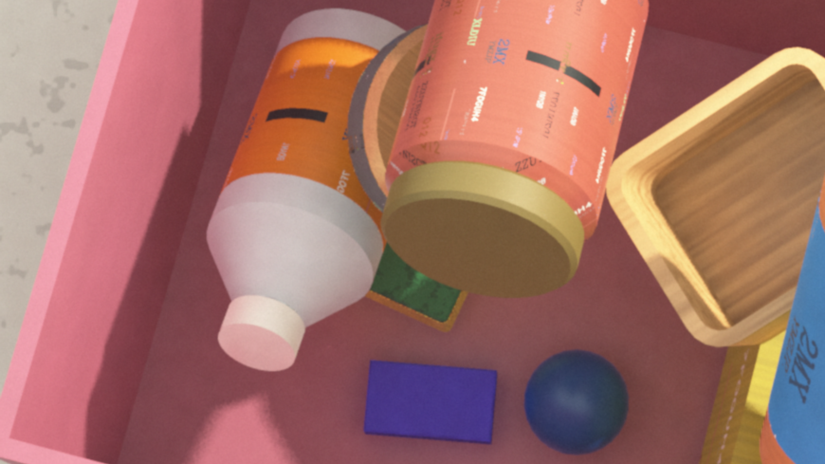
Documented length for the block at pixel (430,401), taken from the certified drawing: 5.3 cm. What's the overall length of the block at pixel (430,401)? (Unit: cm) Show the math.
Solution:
Real size = 5.3 cm (your figure)
There's nothing to calculate: the length is 5.3 cm.
